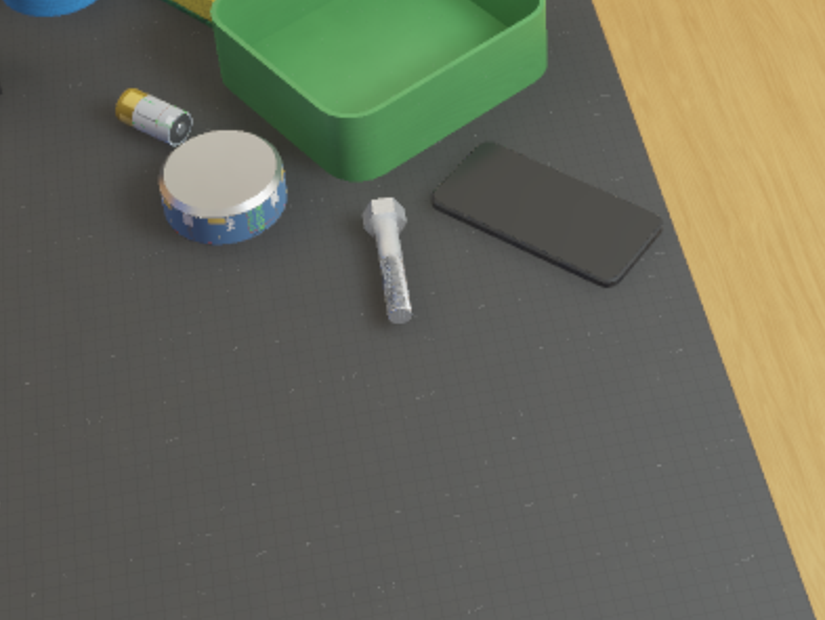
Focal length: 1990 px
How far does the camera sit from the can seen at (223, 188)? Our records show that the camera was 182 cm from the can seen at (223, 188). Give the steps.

Depth = 182.0 cm (your figure)
No estimate is needed, so the answer is 182.0 cm.
